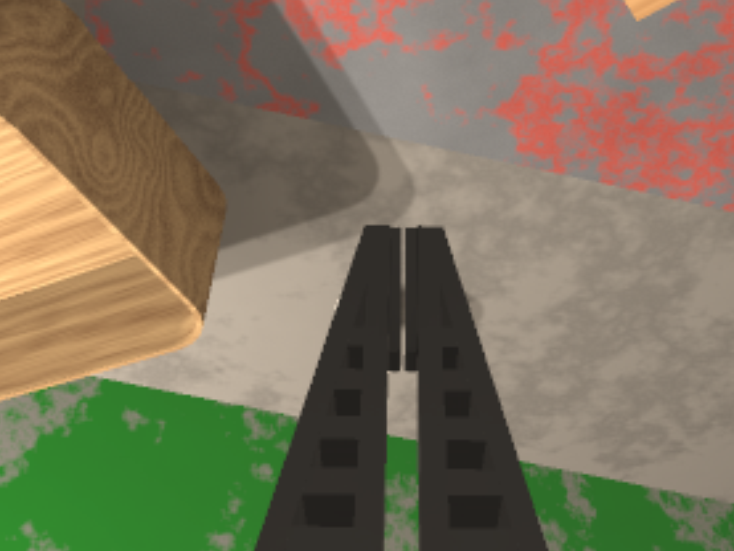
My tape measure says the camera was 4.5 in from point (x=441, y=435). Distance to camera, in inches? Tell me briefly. 4.5 in.
